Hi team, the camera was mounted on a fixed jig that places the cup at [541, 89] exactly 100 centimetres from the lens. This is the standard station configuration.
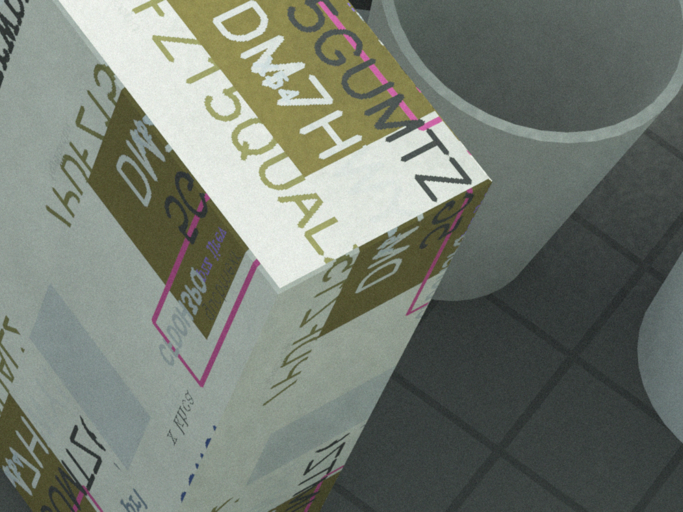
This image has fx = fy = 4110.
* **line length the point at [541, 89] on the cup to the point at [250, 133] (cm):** 19
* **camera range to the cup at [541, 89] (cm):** 100
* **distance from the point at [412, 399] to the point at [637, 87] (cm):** 9
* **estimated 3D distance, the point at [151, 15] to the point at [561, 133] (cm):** 13
